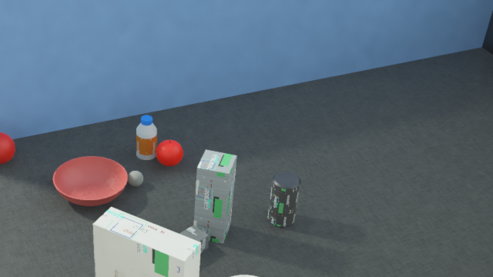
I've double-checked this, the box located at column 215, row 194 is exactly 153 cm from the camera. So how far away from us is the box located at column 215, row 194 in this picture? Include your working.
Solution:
Depth = 153.0 cm, as given
So the depth is 153.0 cm.
